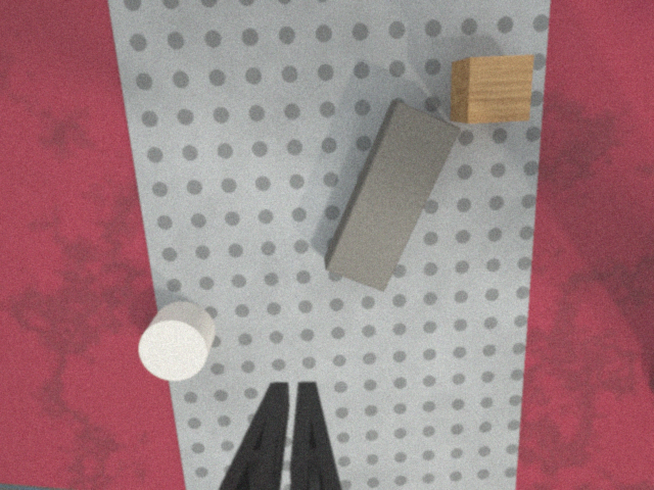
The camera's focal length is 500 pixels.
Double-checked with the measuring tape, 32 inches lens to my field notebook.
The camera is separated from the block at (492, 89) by 10 inches.
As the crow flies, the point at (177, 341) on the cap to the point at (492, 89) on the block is 9 inches.
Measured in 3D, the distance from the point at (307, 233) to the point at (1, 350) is 9 inches.
